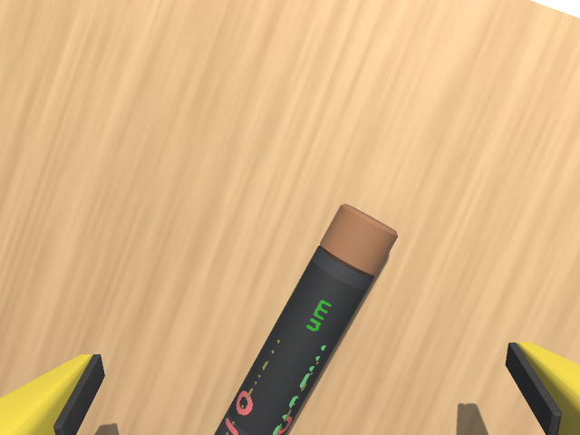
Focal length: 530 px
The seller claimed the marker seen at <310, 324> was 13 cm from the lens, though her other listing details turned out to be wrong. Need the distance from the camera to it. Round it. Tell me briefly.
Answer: The marker seen at <310, 324> sits 15 cm from the camera.
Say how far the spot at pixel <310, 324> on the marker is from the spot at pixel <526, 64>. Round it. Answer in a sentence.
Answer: Measured in 3D, the distance from the spot at pixel <310, 324> on the marker to the spot at pixel <526, 64> is 10 cm.
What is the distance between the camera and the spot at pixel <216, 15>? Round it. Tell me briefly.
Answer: The depth of the spot at pixel <216, 15> is 16 cm.
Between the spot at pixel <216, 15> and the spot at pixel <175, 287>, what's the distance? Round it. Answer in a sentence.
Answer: From the spot at pixel <216, 15> to the spot at pixel <175, 287> it is 9 cm.
